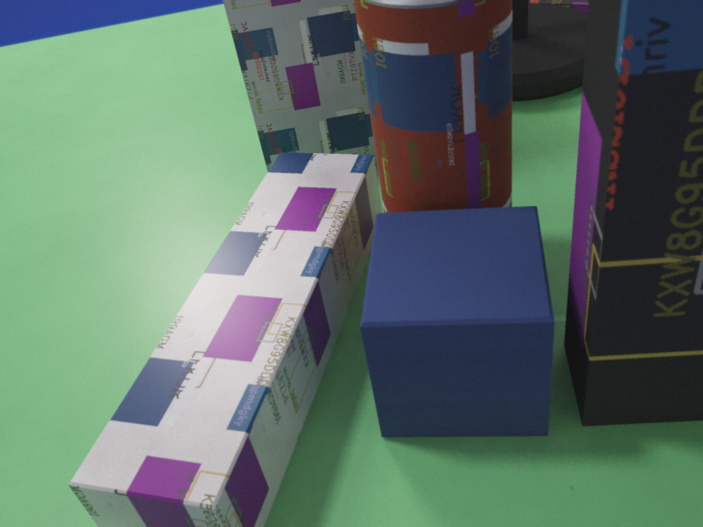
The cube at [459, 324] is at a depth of 21 cm.
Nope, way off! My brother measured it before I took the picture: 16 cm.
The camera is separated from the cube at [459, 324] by 16 cm.
